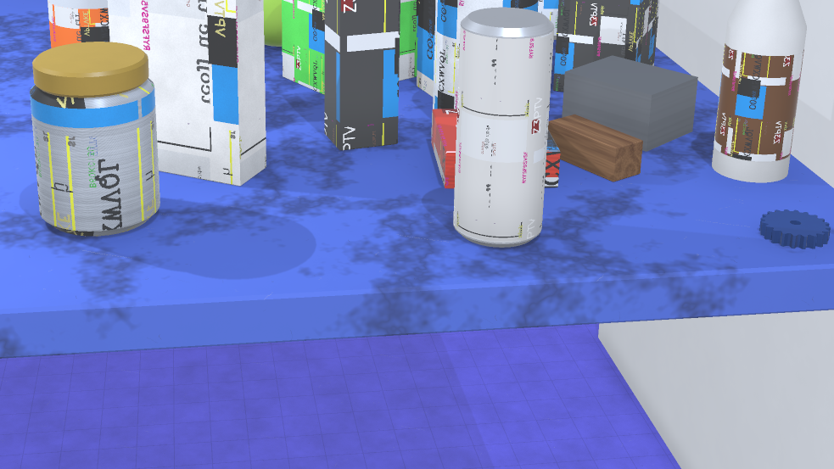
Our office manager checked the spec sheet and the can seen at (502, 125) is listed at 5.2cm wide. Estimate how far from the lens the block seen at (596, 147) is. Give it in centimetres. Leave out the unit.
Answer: 85.7
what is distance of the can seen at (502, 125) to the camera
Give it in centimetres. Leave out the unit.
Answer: 72.7
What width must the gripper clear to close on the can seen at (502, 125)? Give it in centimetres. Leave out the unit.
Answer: 5.2
